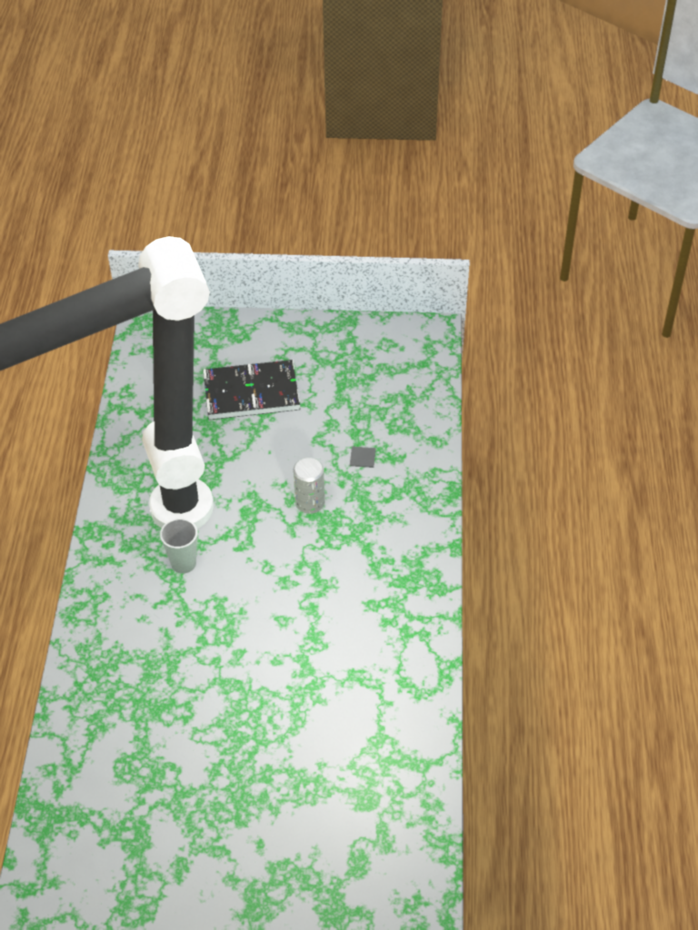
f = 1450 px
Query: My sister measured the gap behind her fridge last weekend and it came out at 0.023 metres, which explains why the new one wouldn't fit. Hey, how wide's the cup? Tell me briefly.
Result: Looks like 0.07 metres.
